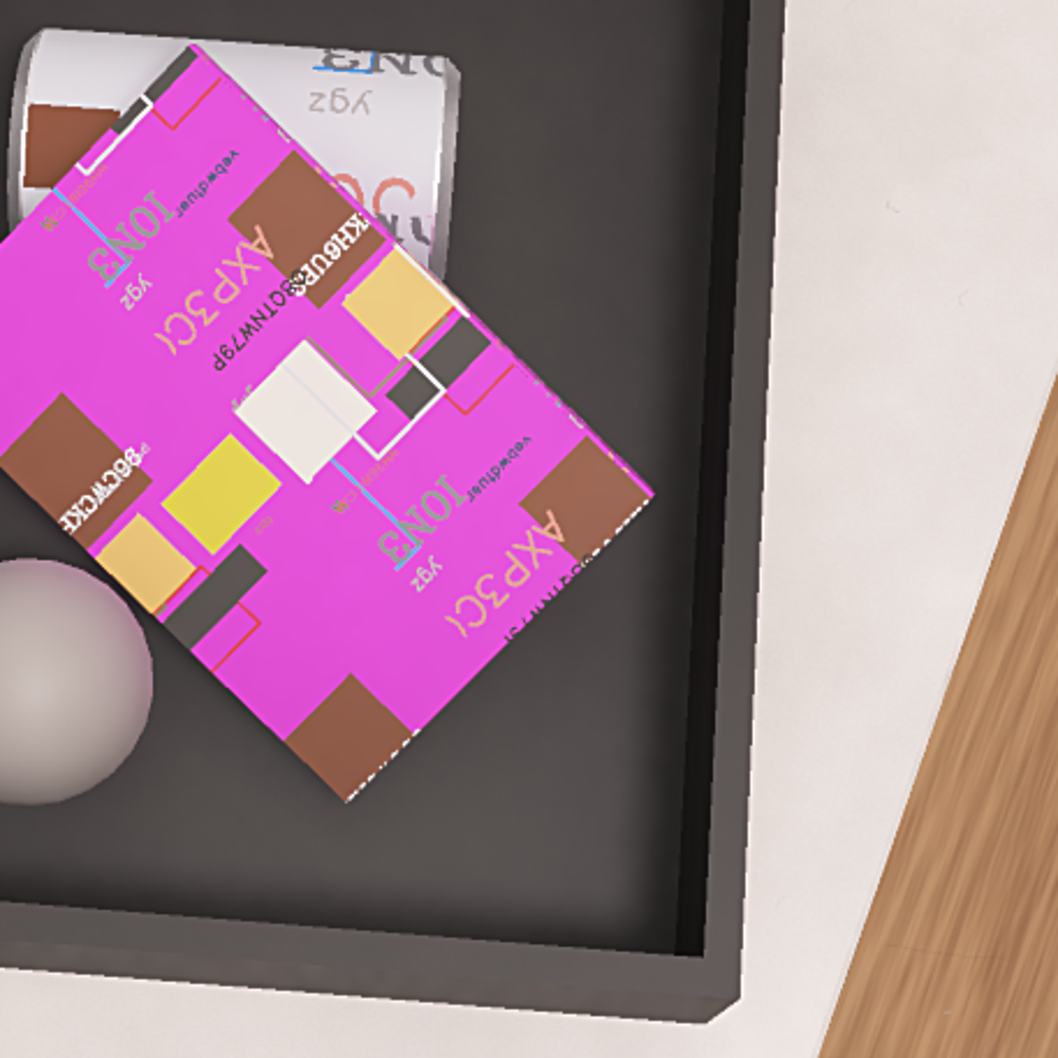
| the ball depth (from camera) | 79.1 cm |
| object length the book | 17.3 cm |
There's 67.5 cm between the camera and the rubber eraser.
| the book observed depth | 82.3 cm |
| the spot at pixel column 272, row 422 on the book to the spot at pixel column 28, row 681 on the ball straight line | 9.8 cm |
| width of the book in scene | 11.9 cm |
